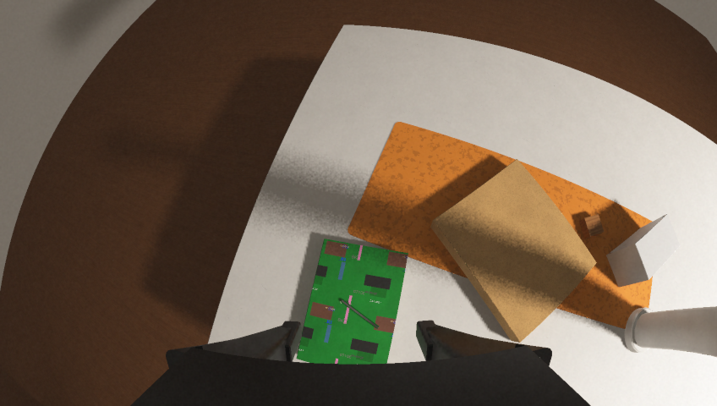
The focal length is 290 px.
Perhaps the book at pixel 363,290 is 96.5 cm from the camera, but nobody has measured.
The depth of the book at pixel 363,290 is 42.3 cm.
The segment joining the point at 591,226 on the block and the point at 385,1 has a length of 206.8 cm.
